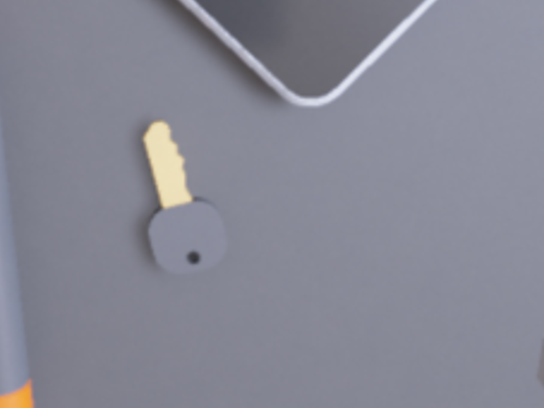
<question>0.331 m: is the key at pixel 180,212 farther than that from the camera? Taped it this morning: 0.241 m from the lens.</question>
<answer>No</answer>
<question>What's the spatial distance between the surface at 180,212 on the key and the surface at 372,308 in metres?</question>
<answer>0.063 m</answer>
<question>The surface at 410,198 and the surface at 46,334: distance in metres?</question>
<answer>0.108 m</answer>
